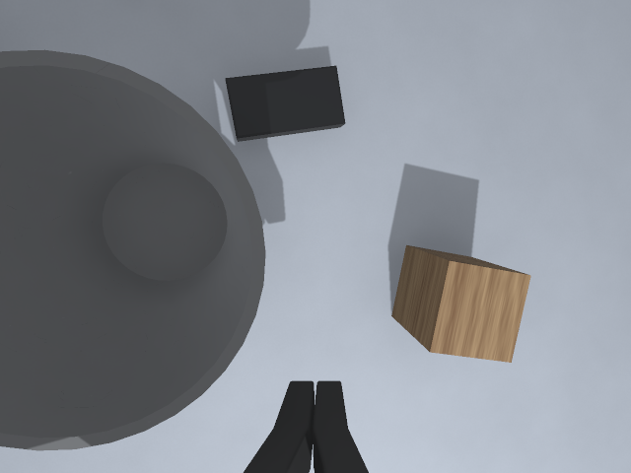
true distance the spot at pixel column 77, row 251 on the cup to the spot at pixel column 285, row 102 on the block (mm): 105
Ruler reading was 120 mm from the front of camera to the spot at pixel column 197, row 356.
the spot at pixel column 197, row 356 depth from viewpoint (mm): 120
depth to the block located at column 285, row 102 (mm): 200
